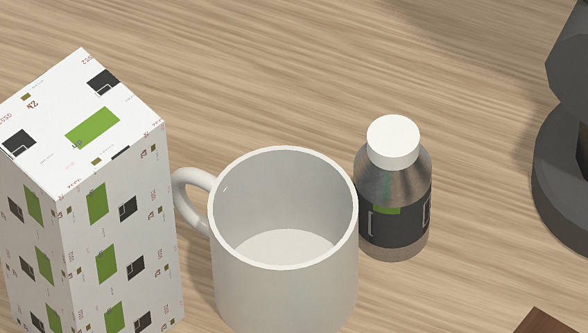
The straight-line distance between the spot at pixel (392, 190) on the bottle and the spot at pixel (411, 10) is 20 centimetres.
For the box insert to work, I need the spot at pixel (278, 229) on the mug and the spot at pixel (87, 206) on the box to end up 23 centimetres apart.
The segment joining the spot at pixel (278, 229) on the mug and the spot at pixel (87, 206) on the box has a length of 21 centimetres.
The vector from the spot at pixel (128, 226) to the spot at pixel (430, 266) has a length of 22 centimetres.
